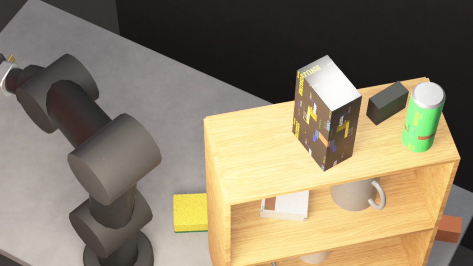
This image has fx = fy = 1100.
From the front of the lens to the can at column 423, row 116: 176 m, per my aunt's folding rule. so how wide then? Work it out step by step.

176 m can't be right, so I'll go by the picture.
Depth: about 175.6 cm
Edge pixels: (407, 112), (438, 121)
Apparent size = sqrt((438 - 407)^2 + (121 - 112)^2) = 32 px
Real size = depth * apparent size / focal length = 175.6 * 32 / 1100 = 5.1 cm
